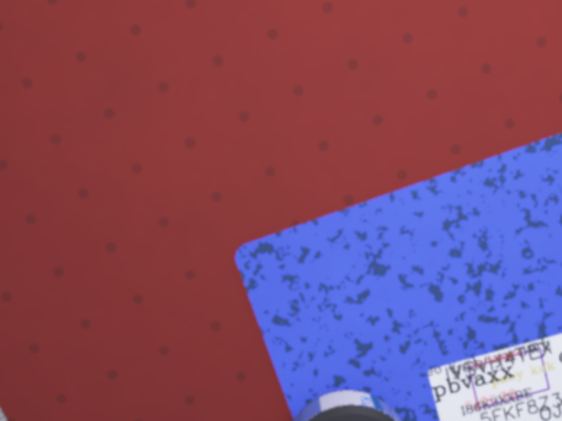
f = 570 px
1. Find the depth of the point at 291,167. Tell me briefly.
Maybe 14.7 inches.
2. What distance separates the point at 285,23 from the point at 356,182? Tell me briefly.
approx 4.3 inches
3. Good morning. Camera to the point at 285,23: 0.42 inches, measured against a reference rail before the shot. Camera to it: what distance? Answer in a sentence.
0.42 inches can't be right. It looks like about 14.6 inches.
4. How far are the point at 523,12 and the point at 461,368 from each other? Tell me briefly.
Approximately 9.3 inches.
